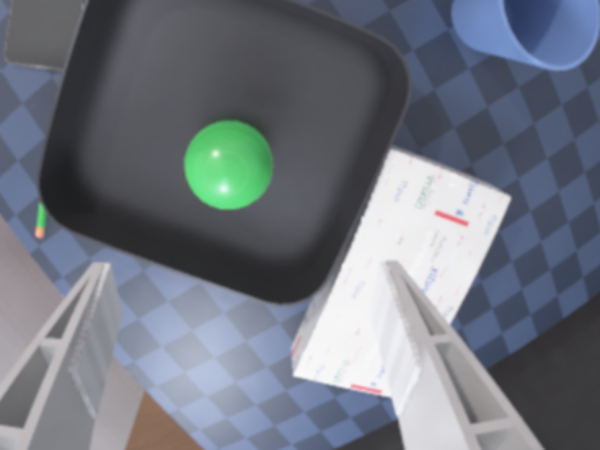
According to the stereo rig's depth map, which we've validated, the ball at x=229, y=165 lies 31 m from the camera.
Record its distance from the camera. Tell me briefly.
About 30.7 centimetres, going by the photo. Is 31 m a typo?
